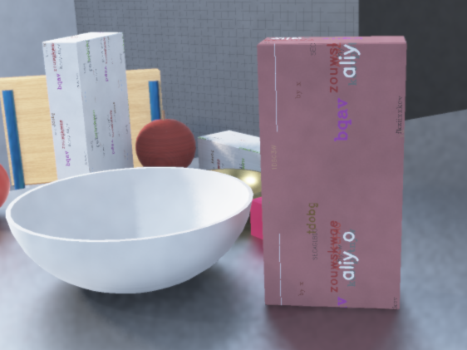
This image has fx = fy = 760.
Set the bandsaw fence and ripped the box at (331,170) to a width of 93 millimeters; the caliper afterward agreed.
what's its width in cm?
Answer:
9.3
